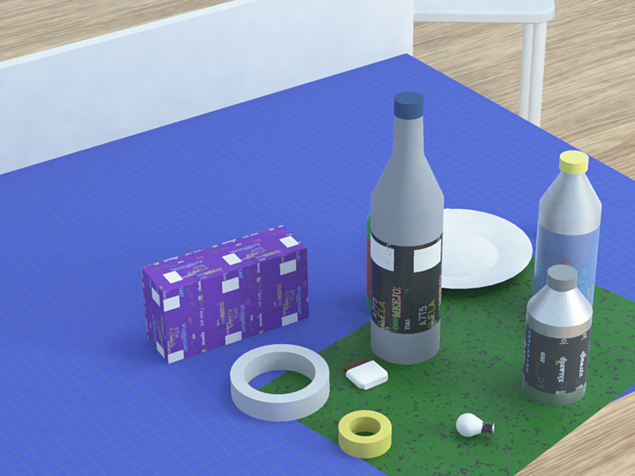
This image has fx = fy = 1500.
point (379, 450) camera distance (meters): 1.49
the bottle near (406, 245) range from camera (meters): 1.55
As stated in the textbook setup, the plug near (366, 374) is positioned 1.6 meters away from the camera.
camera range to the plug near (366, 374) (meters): 1.6
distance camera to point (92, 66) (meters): 2.03
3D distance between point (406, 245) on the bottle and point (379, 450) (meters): 0.21
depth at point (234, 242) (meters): 1.67
